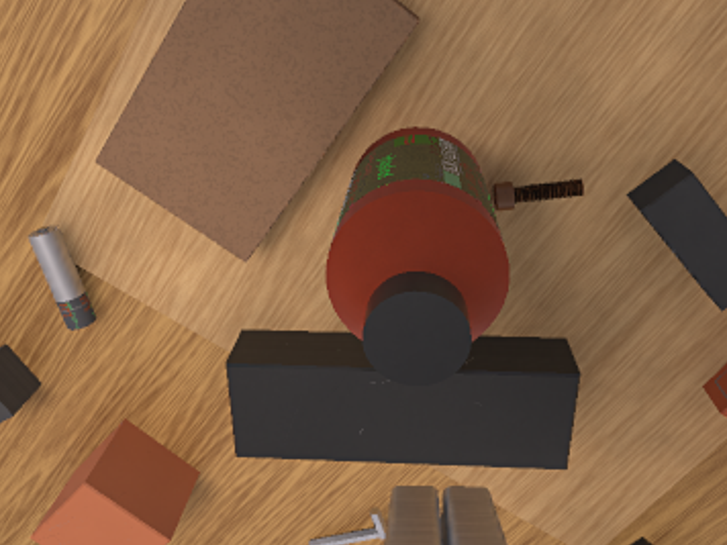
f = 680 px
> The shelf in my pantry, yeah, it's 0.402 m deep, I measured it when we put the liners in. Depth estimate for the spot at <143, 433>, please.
0.371 m
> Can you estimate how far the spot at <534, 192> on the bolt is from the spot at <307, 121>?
0.101 m
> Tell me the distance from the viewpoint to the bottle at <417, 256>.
0.197 m
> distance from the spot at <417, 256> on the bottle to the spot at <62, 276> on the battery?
0.2 m
